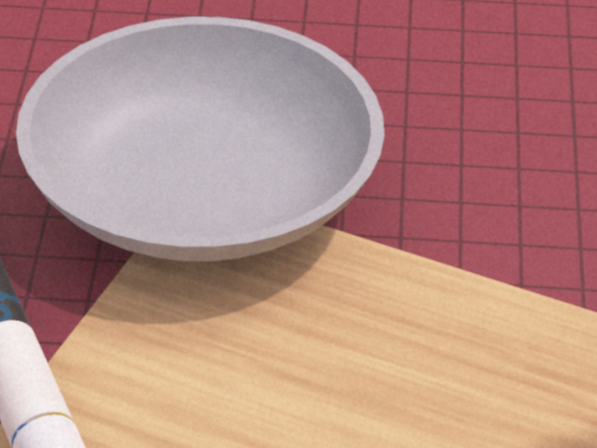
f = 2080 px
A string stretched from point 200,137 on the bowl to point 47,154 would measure 0.039 metres.
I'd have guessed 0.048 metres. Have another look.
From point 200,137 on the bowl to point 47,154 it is 0.039 metres.
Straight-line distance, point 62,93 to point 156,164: 0.028 metres.
